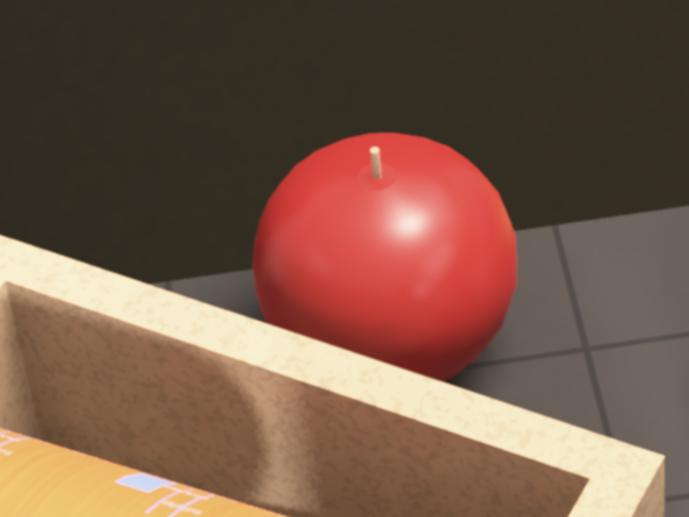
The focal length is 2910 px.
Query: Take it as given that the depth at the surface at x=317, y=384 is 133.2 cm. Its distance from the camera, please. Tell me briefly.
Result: The camera is 133.2 cm from the surface at x=317, y=384.
